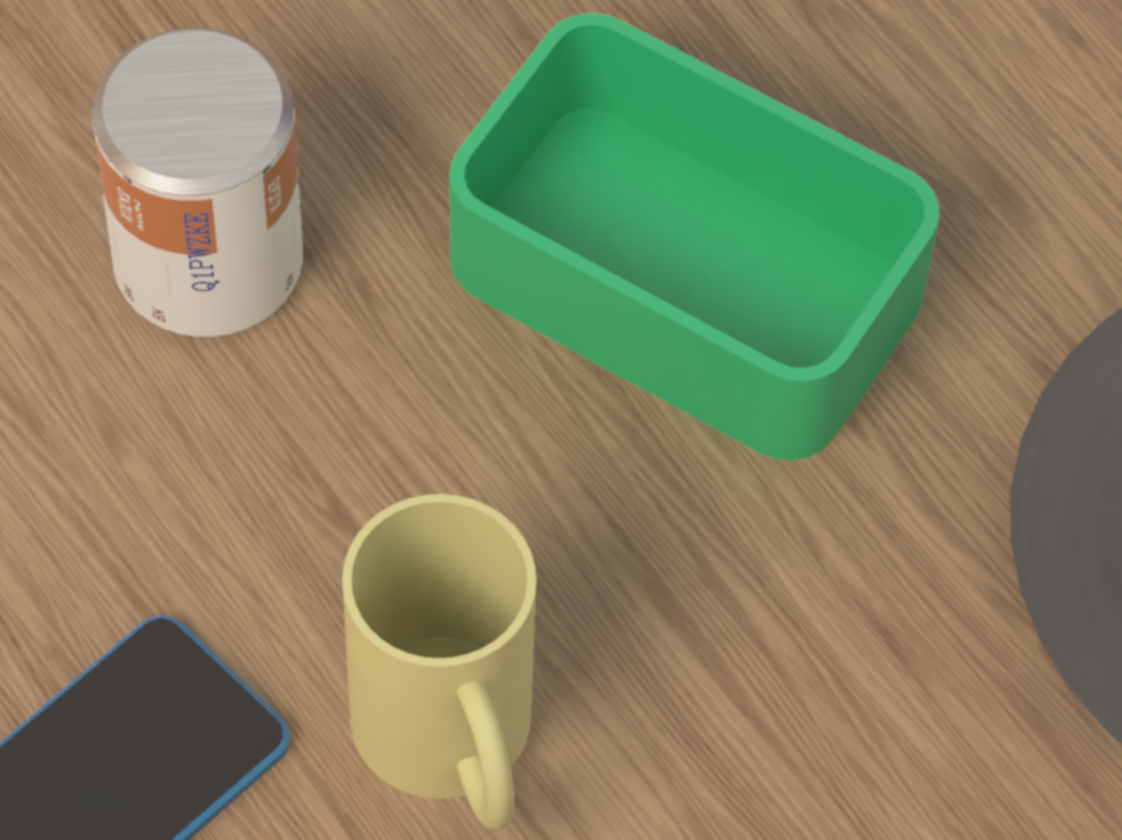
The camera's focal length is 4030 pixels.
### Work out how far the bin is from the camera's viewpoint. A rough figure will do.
About 1.6 m from the camera.

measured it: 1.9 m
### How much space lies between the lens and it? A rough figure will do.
The camera is 1.9 m from the bin.

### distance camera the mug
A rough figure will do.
1.8 m.

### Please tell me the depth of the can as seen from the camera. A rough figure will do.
1.8 m from the camera.

